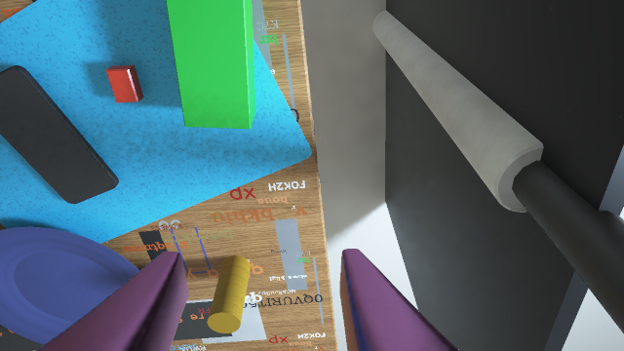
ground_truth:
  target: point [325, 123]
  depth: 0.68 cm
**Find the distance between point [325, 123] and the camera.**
That 0.68 cm doesn't fit this picture. I'd estimate 133.8 cm.

